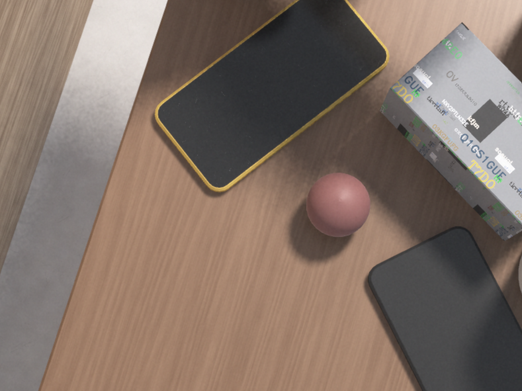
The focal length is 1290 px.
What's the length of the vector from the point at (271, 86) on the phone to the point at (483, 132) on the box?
15.4 cm
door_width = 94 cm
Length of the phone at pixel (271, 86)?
15.6 cm
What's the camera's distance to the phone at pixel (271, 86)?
88.7 cm
